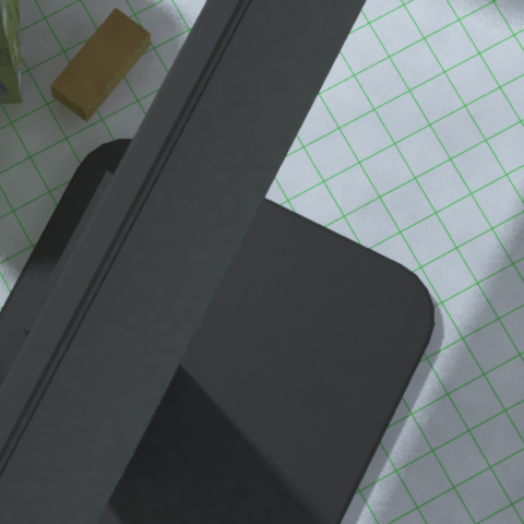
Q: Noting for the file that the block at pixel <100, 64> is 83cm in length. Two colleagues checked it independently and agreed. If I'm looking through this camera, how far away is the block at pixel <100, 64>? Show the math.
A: 83cm can't be right, so I'll go by the picture.
Actual span ≈ 4.8 cm
Opposite edges: (66, 106), (136, 22)
Span in pixels = √((136 - 66)² + (106 - 22)²) = 109 px
Focal length ≈ 2190 px
Depth = focal length · actual span / span in pixels = 2190 · 4.8 / 109 = 96.4 cm
